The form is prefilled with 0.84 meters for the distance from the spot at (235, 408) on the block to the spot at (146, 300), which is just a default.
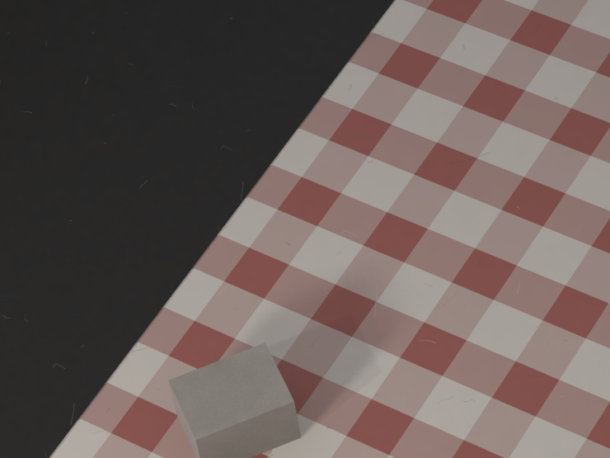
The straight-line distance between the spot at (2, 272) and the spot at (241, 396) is 1.27 meters.
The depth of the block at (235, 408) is 1.26 meters.
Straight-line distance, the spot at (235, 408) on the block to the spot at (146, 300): 1.22 meters.
